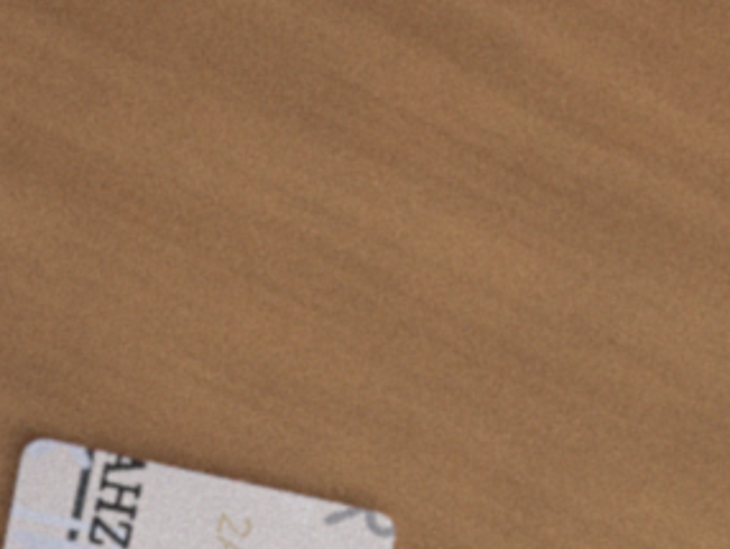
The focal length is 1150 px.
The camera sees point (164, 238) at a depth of 16cm.
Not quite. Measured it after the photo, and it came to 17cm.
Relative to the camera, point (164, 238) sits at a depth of 17cm.
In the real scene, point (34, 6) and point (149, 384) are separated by 6cm, point to point.
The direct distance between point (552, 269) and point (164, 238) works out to 6cm.
